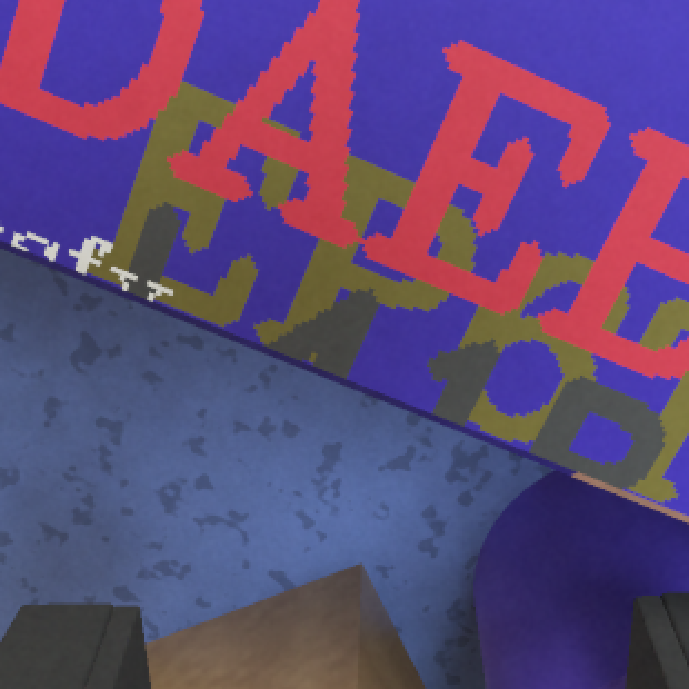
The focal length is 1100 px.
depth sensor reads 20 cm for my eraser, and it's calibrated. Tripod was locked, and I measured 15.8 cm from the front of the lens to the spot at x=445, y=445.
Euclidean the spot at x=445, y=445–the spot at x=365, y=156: 8.8 cm.
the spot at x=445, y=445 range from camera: 15.8 cm.
